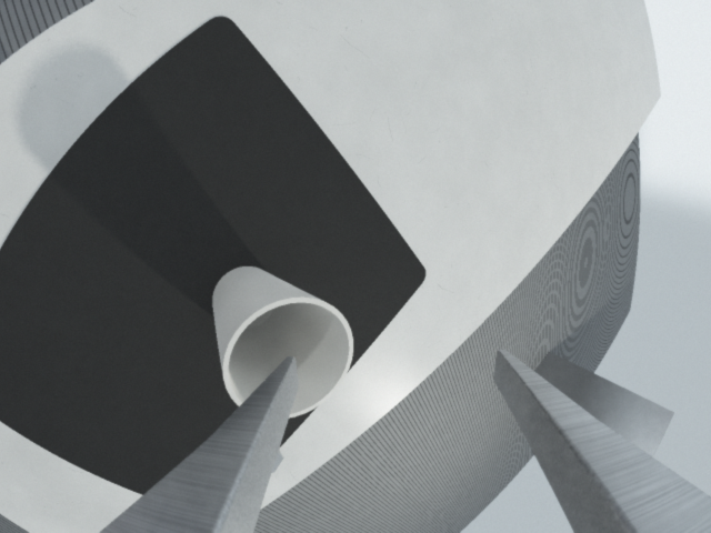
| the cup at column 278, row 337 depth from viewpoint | 10.4 inches |
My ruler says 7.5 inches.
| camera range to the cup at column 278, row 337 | 7.5 inches |
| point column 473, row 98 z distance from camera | 9.8 inches |
